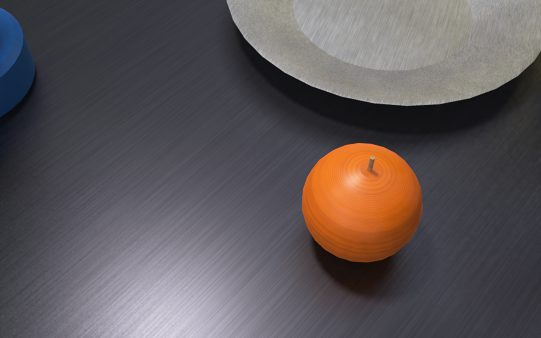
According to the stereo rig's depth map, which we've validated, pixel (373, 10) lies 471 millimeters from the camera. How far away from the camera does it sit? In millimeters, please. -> 471 millimeters
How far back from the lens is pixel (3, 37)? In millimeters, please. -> 401 millimeters
